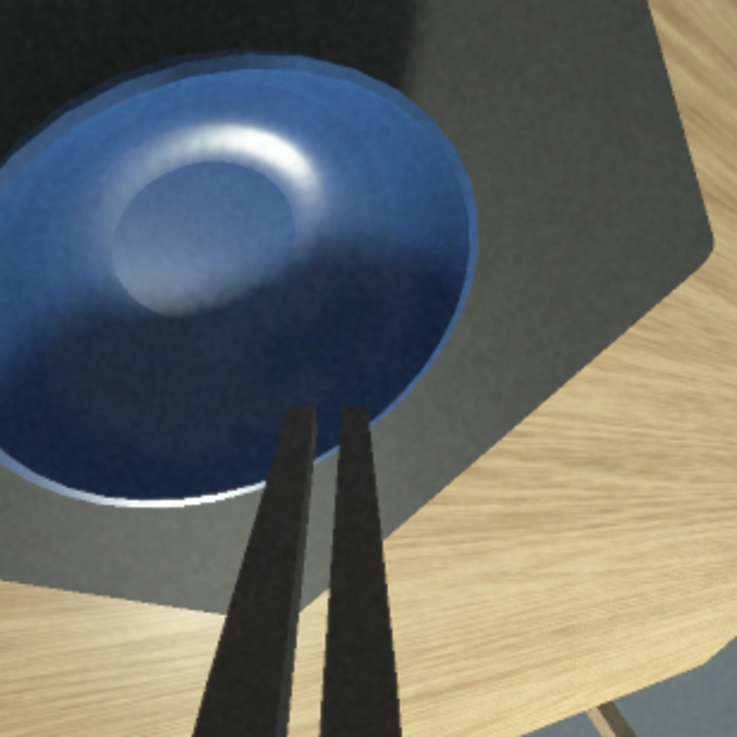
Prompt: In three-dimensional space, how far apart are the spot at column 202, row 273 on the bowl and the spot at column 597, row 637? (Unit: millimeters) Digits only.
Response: 769

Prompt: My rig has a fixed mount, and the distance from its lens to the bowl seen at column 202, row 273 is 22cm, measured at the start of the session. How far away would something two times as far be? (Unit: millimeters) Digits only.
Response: 440

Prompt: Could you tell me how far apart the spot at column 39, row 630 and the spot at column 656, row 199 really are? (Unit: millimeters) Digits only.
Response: 354

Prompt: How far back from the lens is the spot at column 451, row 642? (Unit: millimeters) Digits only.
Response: 595

